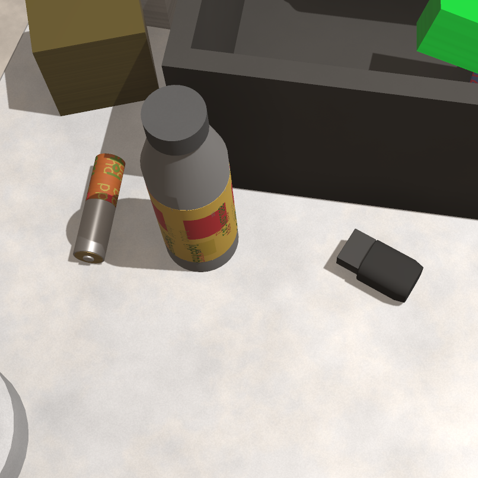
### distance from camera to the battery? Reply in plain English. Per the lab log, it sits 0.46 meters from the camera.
That's 0.46 meters.

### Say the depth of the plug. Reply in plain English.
The camera is 0.445 meters from the plug.

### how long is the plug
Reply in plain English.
0.042 meters end to end.

